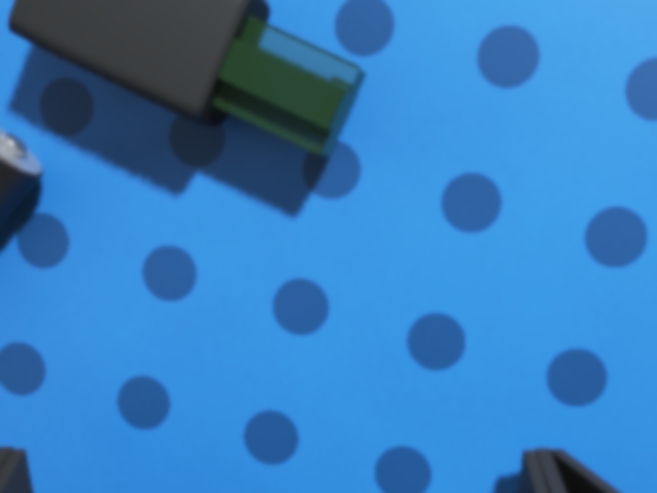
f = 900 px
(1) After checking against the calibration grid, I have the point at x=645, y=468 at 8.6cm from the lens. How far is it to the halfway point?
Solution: 4.3cm
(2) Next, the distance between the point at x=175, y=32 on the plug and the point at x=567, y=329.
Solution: around 4.6cm
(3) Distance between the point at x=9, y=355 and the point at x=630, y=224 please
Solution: around 6.6cm
